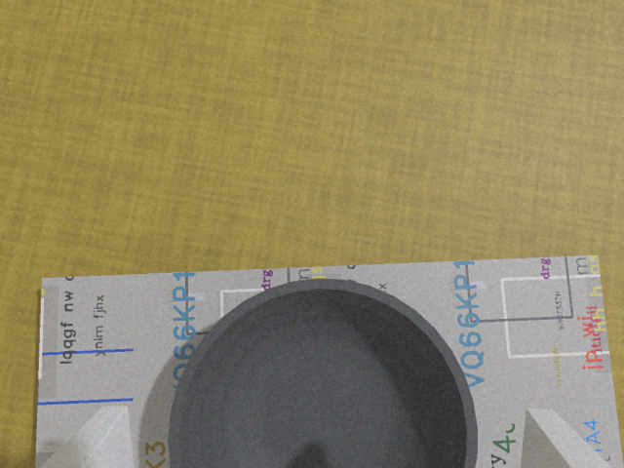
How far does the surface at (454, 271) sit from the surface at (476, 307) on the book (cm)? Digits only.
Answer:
1.4
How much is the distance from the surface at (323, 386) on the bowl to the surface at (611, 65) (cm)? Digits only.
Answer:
16.4
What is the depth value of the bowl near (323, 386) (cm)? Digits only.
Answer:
14.9
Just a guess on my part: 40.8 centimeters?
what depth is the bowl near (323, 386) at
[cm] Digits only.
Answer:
14.9
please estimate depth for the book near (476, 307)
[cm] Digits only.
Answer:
15.7
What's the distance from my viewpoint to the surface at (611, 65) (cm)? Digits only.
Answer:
18
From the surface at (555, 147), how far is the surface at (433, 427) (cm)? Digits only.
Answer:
11.3
